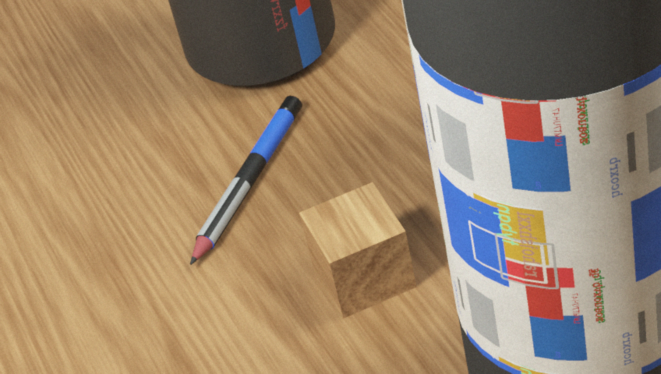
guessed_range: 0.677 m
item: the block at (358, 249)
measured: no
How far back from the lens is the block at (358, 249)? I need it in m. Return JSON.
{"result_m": 0.544}
